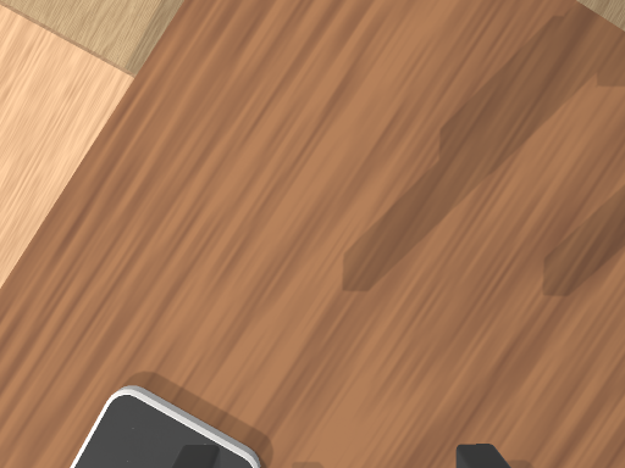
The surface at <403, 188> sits 207mm from the camera.
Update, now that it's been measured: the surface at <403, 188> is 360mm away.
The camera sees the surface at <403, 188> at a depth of 360mm.
